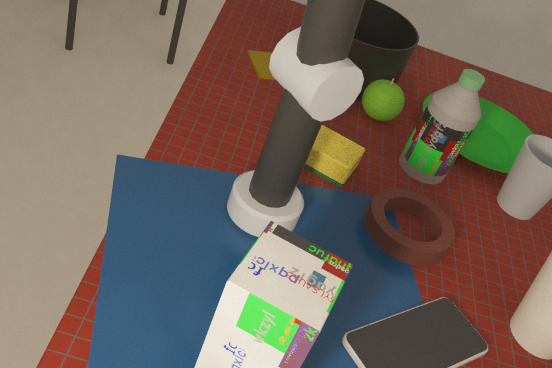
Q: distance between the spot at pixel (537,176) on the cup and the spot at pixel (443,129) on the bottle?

~137 mm

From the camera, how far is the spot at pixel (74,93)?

~2276 mm

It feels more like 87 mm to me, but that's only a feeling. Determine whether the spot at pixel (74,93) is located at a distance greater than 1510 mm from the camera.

Yes

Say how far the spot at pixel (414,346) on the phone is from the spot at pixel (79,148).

~1629 mm

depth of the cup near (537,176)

~847 mm

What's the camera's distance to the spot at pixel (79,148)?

~2076 mm

